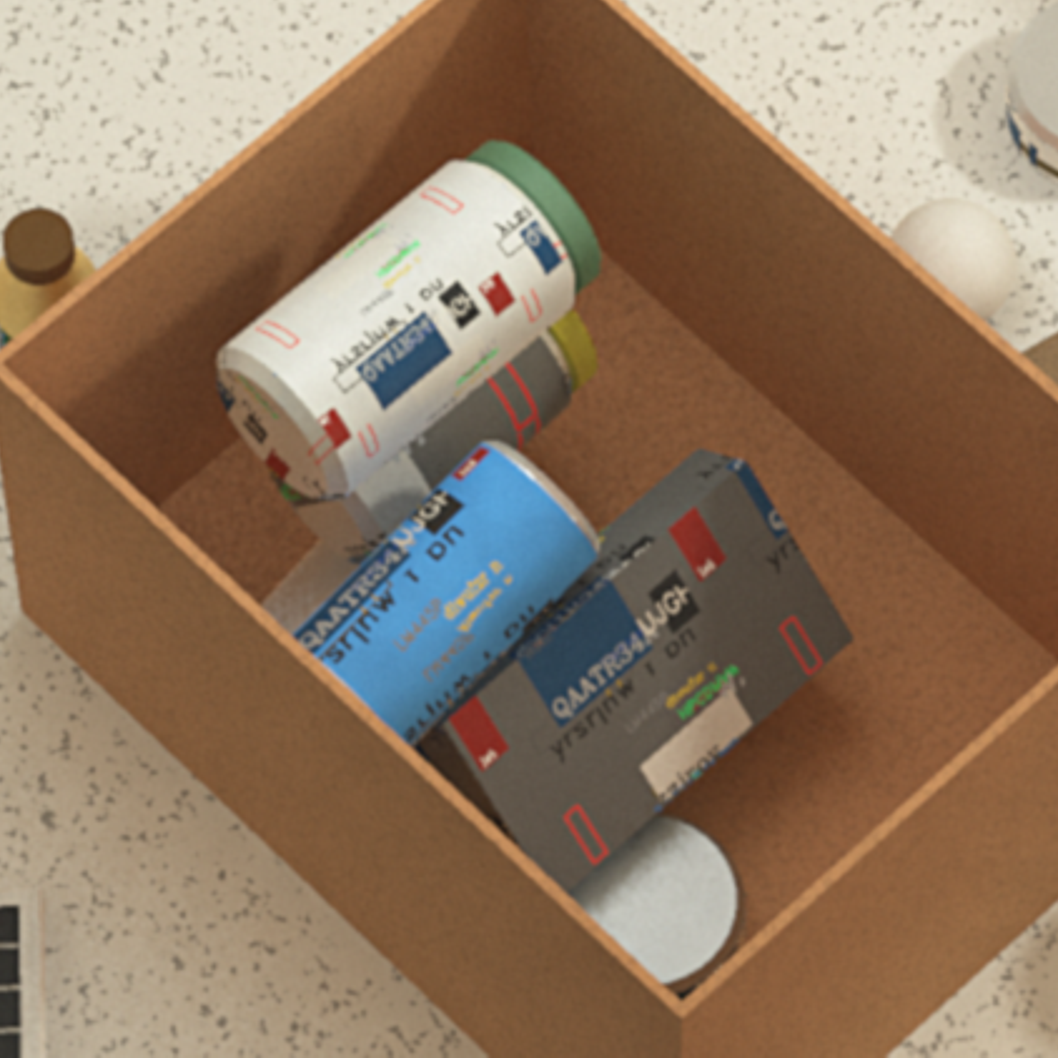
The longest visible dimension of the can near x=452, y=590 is 0.12 metres.
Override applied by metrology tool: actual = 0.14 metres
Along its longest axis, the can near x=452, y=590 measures 0.14 metres.
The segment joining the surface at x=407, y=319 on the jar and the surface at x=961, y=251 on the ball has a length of 0.38 metres.
